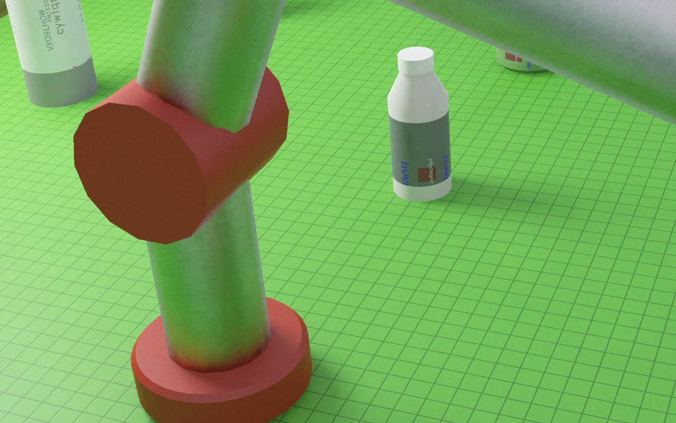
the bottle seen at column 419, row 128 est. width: 5.1 centimetres
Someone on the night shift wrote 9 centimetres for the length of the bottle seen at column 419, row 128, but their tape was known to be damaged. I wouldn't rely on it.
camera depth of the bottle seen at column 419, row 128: 96.6 centimetres
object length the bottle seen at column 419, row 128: 13.4 centimetres
